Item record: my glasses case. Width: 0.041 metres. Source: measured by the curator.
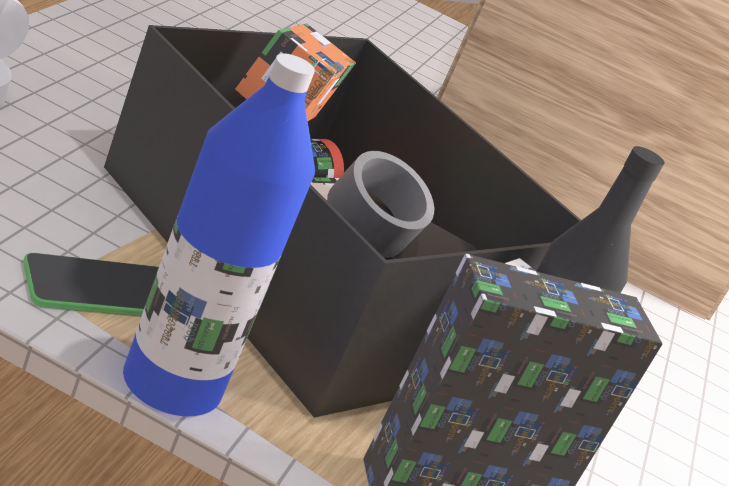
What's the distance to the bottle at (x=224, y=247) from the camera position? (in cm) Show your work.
Real span ≈ 8.5 cm
Opposite edges: (178, 215), (281, 252)
Span in pixels = √((281 − 178)² + (252 − 215)²) = 109 px
Focal length ≈ 1240 px
Depth = focal length × real span ÷ span in pixels = 1240 × 8.5 ÷ 109 = 96.7 cm
